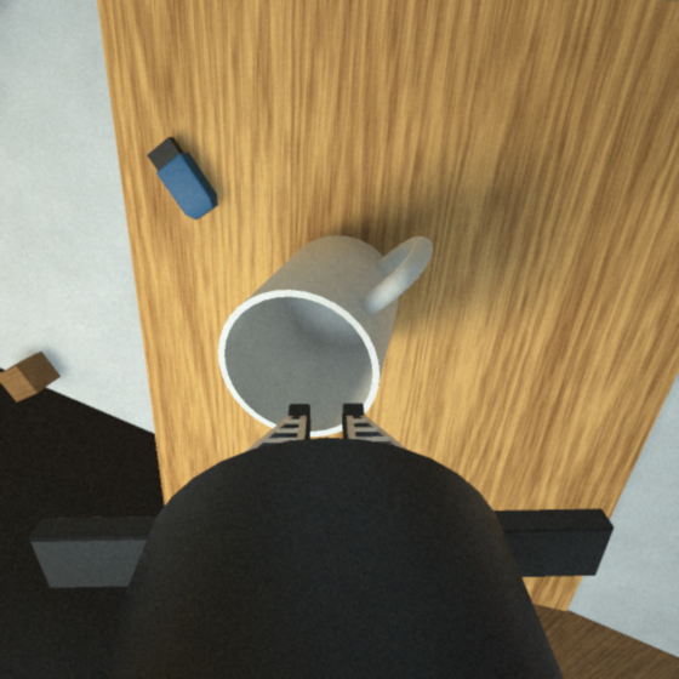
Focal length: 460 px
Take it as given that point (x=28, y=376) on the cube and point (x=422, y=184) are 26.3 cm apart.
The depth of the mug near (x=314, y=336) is 25.2 cm.
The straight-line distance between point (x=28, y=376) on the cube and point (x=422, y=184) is 26.3 cm.
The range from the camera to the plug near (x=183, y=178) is 22.3 cm.
